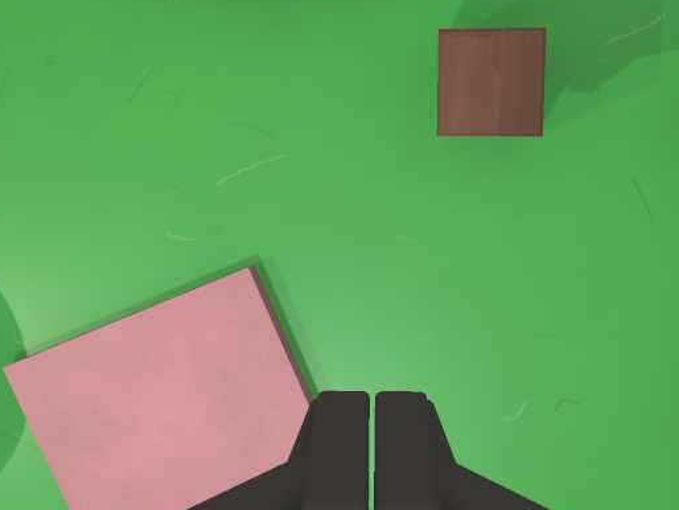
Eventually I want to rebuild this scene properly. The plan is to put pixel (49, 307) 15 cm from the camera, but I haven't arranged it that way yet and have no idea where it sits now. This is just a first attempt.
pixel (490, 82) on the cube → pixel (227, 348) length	11.4 cm
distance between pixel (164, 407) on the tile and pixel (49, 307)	5.1 cm
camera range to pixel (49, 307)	25.3 cm
